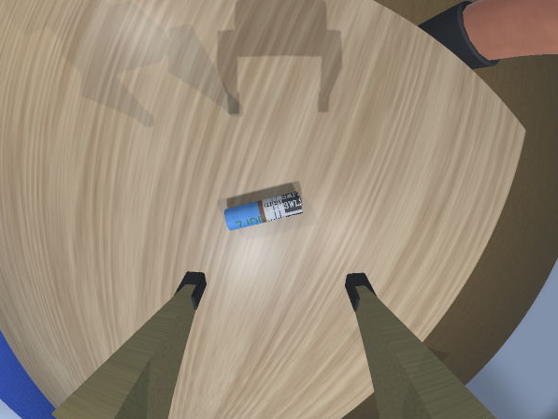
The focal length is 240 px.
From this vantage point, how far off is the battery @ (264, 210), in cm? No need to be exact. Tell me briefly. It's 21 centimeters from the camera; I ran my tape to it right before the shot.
21 centimeters, going by the figure you gave.
